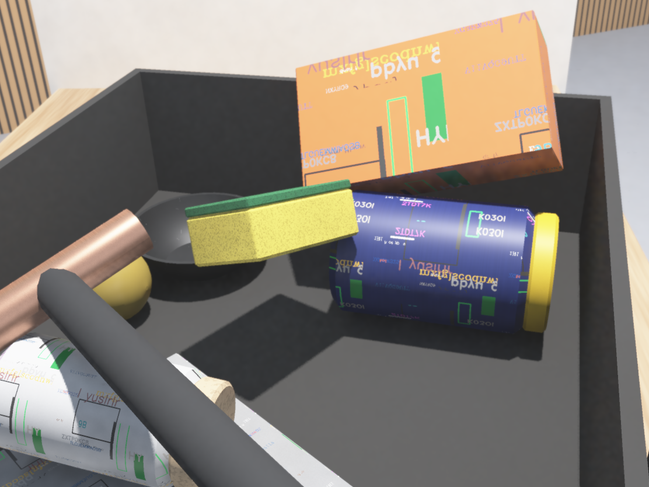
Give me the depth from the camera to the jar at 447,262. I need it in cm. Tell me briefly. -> 49.5 centimetres.
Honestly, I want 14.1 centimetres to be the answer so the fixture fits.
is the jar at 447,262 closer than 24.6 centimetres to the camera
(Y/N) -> N.
